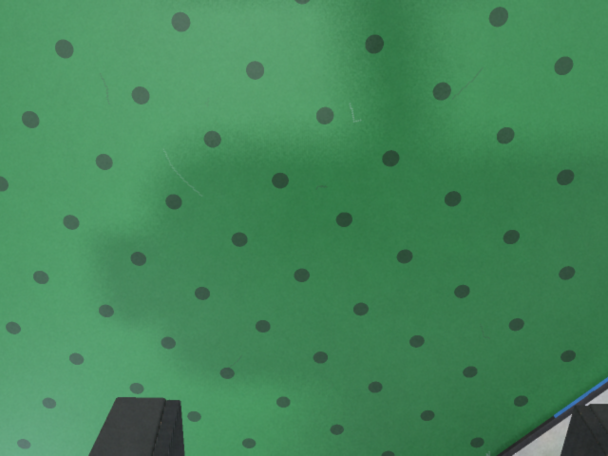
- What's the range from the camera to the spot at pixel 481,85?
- ~11.9 cm
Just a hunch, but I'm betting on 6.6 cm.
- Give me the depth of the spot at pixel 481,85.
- ~11.9 cm
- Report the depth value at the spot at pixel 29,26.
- ~11.1 cm
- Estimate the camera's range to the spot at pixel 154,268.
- ~13.4 cm
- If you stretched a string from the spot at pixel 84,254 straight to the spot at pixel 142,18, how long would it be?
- ~5.3 cm
